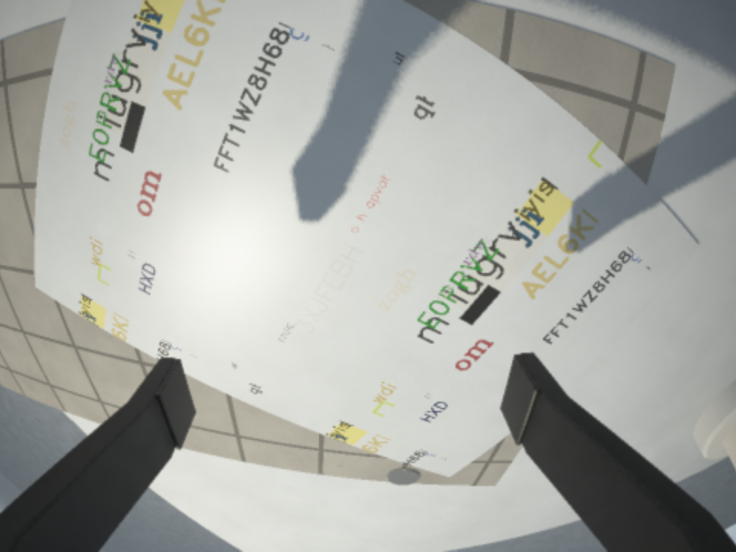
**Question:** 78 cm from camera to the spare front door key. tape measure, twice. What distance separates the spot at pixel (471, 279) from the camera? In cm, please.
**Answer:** around 16.3 cm

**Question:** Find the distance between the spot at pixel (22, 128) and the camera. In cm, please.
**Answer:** around 13 cm

